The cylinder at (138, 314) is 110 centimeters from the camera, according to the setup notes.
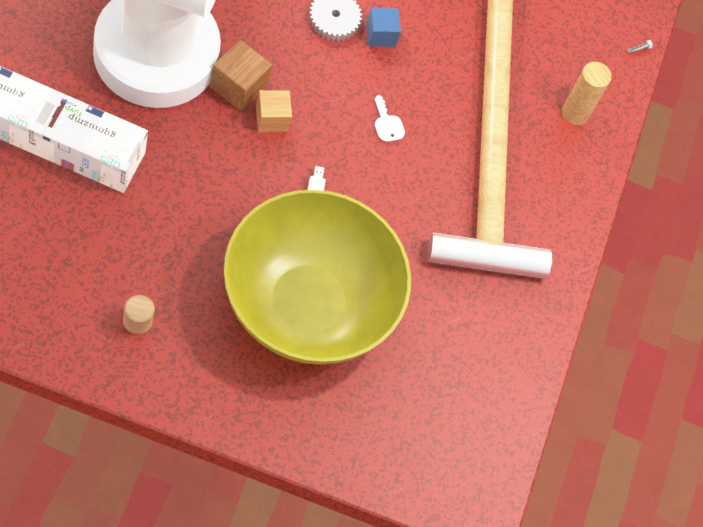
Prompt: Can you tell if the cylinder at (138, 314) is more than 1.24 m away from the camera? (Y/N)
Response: N

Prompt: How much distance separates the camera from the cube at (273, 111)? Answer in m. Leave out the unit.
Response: 1.18

